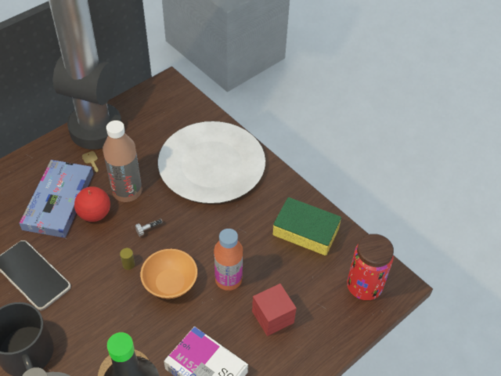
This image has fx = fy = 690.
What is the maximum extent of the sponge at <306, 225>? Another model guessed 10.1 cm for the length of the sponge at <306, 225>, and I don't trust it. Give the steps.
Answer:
Depth ≈ 125.0 cm
Endpoints: (278, 214), (335, 236)
Span in pixels = sqrt((335 - 278)^2 + (236 - 214)^2) = 61 px
True span = depth * span in pixels / focal length = 125.0 * 61 / 690 = 11.1 cm
